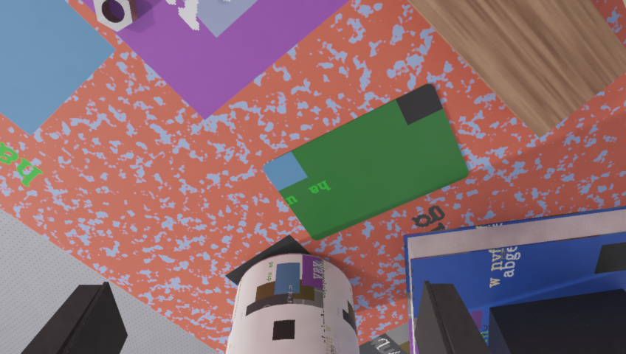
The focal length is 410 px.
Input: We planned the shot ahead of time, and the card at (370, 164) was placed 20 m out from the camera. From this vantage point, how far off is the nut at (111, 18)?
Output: 15.7 cm.
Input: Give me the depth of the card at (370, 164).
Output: About 19.7 cm, going by the photo. Is 20 m a typo?
